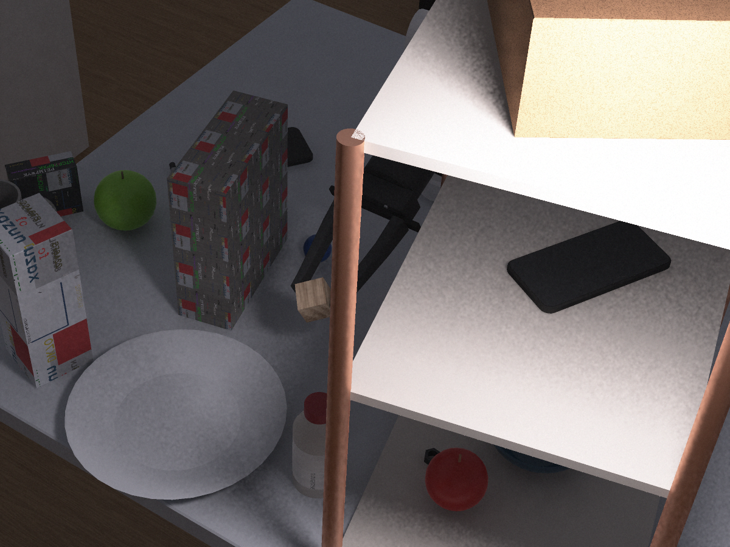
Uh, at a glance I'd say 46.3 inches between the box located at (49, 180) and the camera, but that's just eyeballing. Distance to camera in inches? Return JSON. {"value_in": 60}
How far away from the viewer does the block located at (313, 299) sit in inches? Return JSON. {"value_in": 51}
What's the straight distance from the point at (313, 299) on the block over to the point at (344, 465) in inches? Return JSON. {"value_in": 9.7}
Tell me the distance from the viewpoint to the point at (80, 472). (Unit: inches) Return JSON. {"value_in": 95.2}
